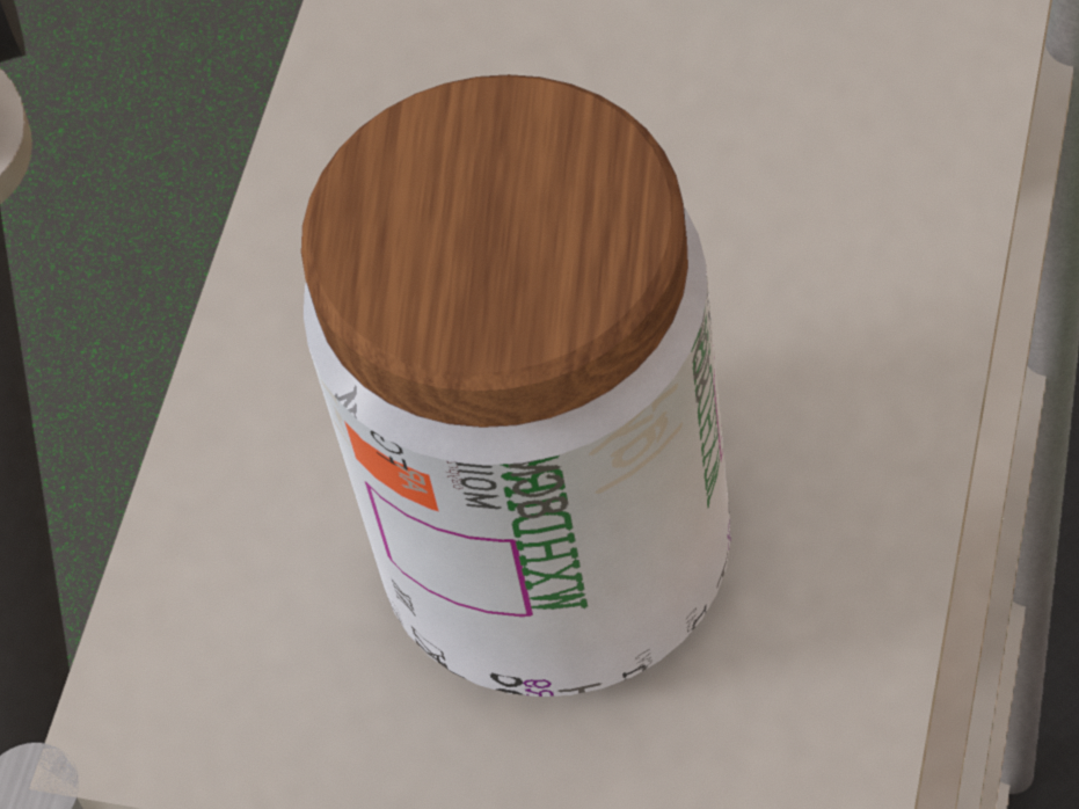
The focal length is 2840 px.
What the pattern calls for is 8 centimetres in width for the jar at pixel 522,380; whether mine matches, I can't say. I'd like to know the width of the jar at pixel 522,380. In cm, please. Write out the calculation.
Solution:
Depth ~ 47.0 cm
Opposite edges: (327, 404), (716, 367)
Apparent size = sqrt((716 - 327)**2 + (404 - 367)**2) = 391 px
Real size = depth * apparent size / focal length = 47.0 * 391 / 2840 = 6.5 cm
